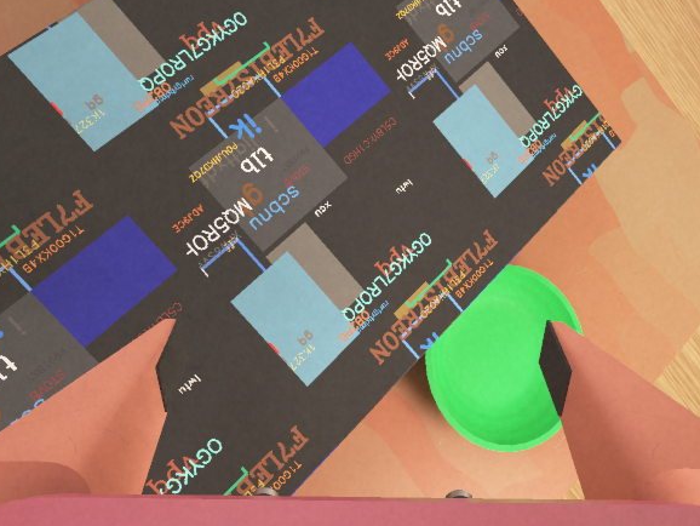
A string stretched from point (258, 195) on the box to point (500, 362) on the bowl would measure 6 inches.
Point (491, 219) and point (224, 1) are 5 inches apart.
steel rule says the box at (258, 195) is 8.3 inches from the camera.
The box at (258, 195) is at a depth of 8.3 inches.
